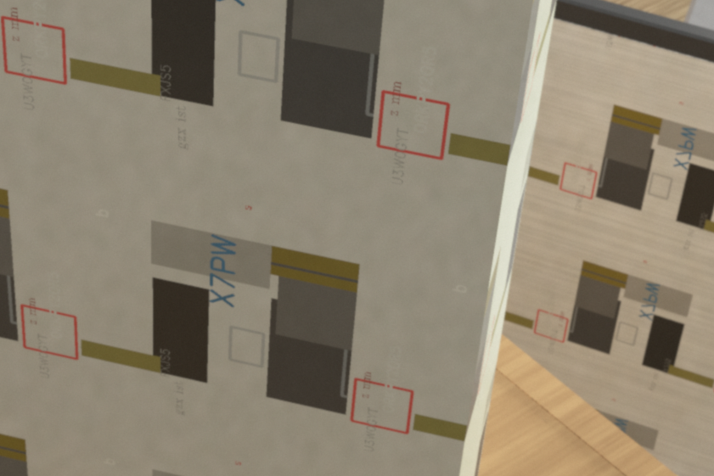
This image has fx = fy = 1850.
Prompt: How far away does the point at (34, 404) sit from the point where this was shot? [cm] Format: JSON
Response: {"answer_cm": 43.9}

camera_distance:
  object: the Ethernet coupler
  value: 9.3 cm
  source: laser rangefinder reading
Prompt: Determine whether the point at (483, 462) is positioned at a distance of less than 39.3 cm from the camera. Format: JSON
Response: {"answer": false}

